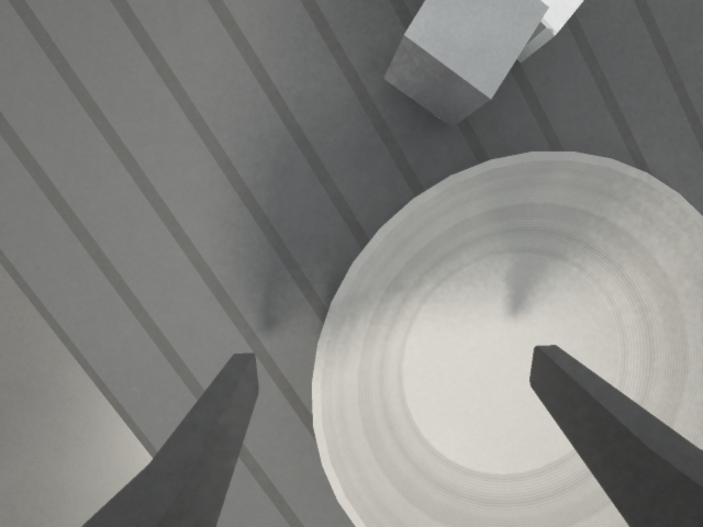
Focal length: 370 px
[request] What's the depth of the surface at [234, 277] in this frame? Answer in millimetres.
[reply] The distance between the lens and the surface at [234, 277] is 139 mm.
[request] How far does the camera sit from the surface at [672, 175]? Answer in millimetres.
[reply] The distance between the lens and the surface at [672, 175] is 152 mm.
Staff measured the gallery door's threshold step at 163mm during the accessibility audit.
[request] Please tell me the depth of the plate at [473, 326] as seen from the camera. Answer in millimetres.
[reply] Seen from the camera, the plate at [473, 326] lies at a depth of 146 mm.
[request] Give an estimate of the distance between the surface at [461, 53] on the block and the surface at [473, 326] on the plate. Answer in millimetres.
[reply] Going straight from the surface at [461, 53] on the block to the surface at [473, 326] on the plate covers 96 mm.
